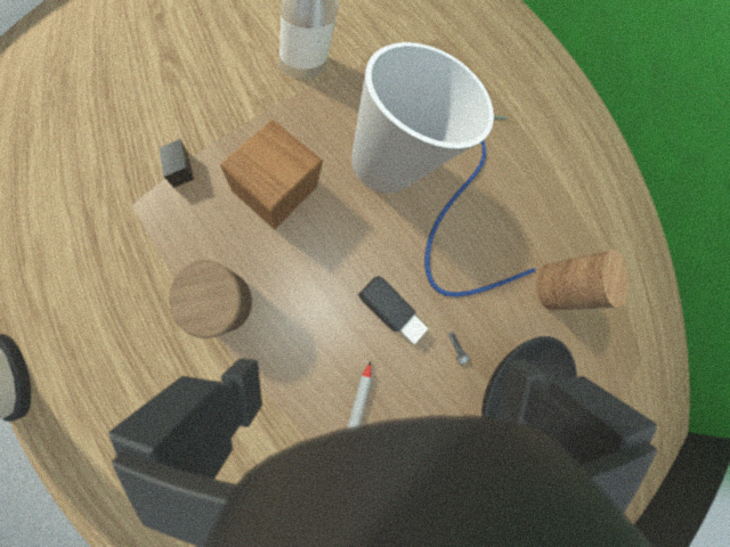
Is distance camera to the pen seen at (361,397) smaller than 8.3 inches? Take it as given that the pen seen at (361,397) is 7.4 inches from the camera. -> Yes
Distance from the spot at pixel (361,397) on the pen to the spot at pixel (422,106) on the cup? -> 7.8 inches
